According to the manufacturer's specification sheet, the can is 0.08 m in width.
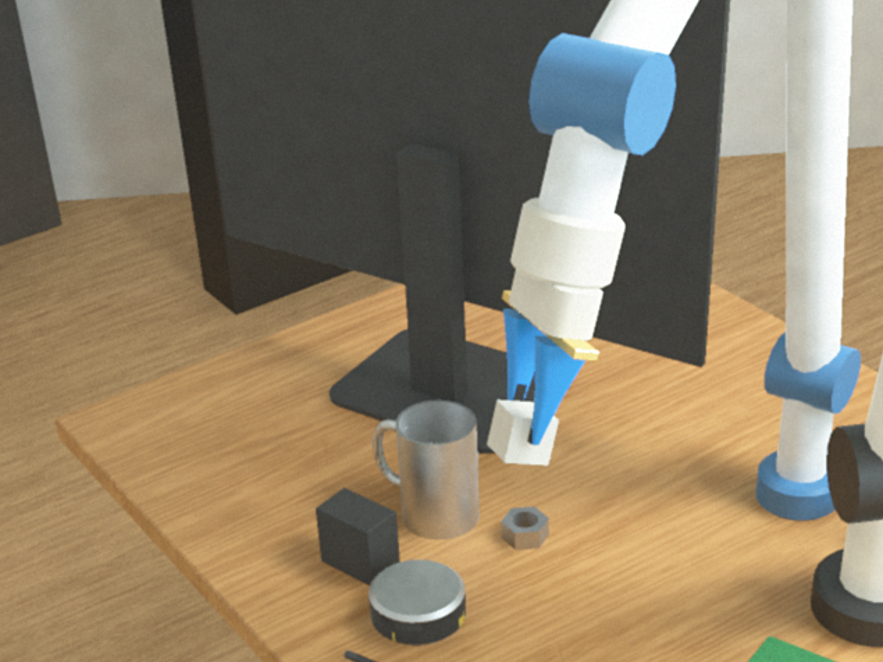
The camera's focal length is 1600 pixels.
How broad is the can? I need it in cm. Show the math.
Real size ≈ 8.0 cm (your figure)
Answer: 8.0 cm
